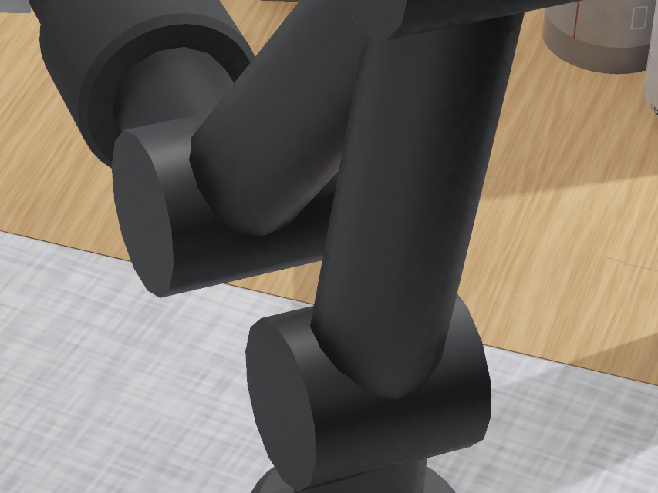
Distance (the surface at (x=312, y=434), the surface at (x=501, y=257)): 0.274 m.
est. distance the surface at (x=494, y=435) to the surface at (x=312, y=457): 0.174 m.
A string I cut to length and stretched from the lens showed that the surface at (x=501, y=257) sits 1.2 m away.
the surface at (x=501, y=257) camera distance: 1.2 m.
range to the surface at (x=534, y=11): 1.357 m.
